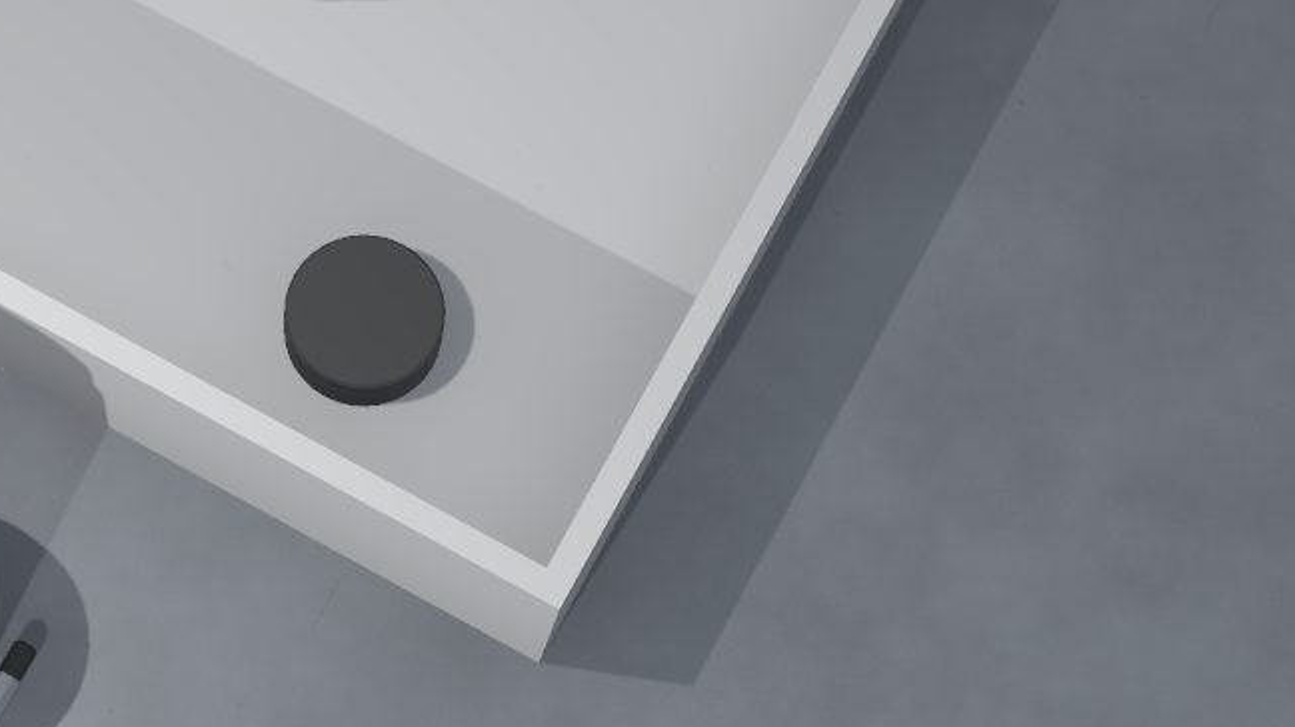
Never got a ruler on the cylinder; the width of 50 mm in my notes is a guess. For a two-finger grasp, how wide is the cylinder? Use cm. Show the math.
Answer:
Distance: about 101.8 cm
Endpoints: (284, 321), (444, 321)
Size in the image = 444 - 284 = 160 px
Focal length: about 3450 px
True size = distance * size in the image / focal length = 101.8 * 160 / 3450 = 4.7 cm
